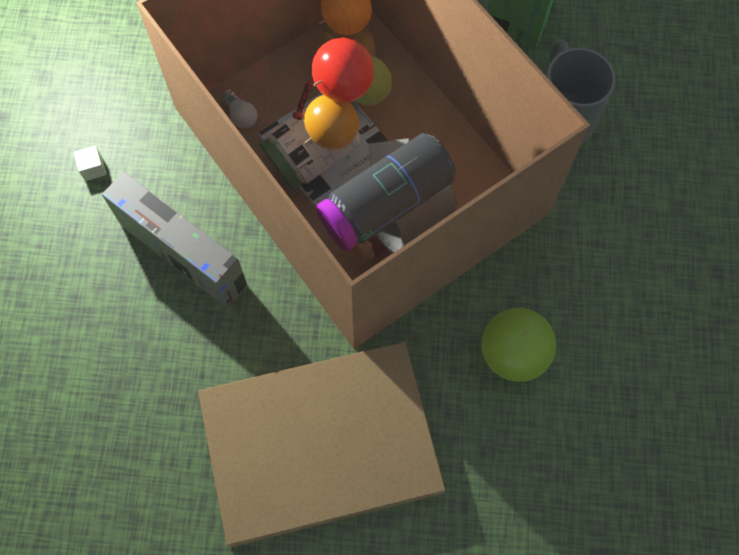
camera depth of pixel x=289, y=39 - 122 centimeters.
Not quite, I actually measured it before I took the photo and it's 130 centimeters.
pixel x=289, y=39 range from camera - 130 centimeters.
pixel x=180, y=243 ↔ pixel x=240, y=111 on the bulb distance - 23 centimeters.
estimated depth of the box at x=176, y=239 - 110 centimeters.
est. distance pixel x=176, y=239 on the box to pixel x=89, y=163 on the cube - 20 centimeters.
